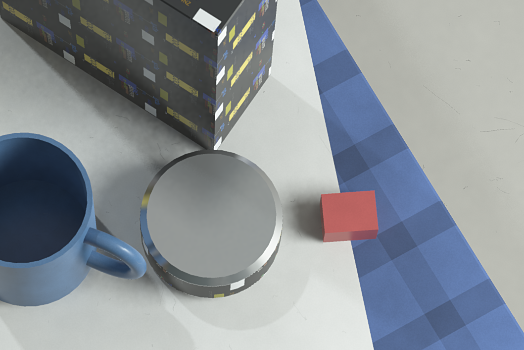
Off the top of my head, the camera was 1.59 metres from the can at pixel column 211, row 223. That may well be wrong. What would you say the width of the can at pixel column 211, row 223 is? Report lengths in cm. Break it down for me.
Depth ≈ 146.6 cm
Opposite edges: (140, 219), (282, 227)
Size in pixels = √((282 − 140)² + (227 − 219)²) = 142 px
Focal length ≈ 2470 px
Actual size = depth × size in pixels ÷ focal length = 146.6 × 142 ÷ 2470 = 8.4 cm
